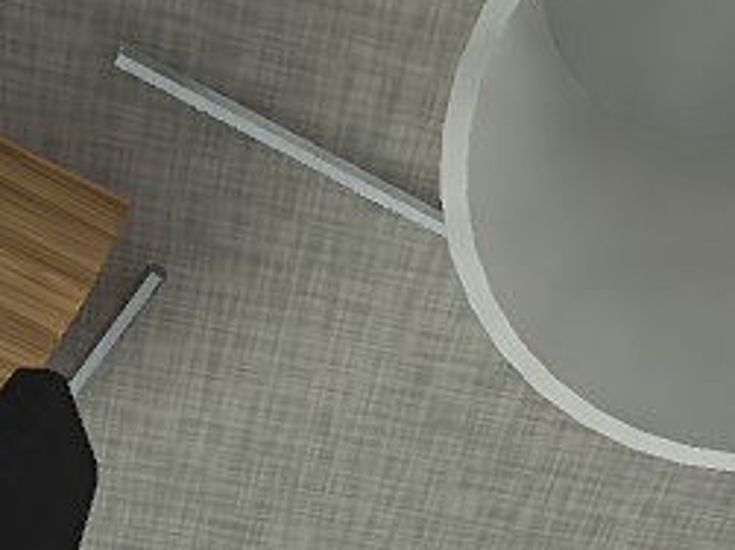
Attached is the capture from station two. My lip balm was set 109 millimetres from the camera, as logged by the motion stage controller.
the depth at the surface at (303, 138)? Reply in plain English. The camera is separated from the surface at (303, 138) by 222 millimetres.
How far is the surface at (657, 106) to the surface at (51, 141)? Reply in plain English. The direct distance between the surface at (657, 106) and the surface at (51, 141) works out to 108 millimetres.
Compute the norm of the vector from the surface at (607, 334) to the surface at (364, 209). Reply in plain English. The segment joining the surface at (607, 334) and the surface at (364, 209) has a length of 73 millimetres.
